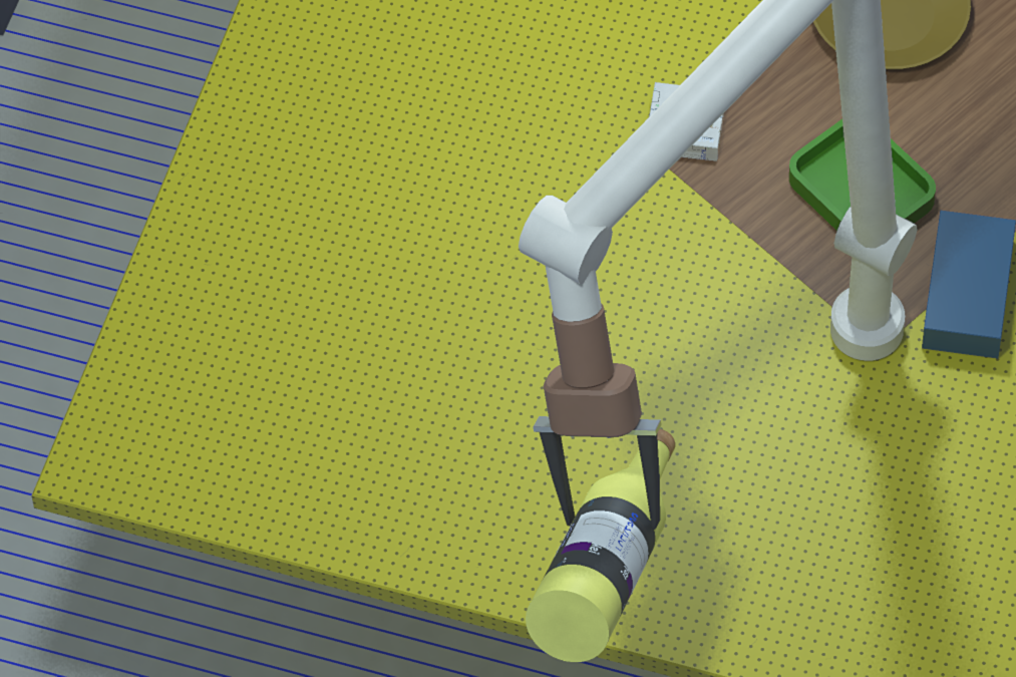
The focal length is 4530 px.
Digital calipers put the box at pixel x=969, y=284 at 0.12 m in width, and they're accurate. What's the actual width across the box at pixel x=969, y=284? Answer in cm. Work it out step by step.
Actual size = 12.0 cm (given)
There's nothing to calculate: the width is 12.0 cm.
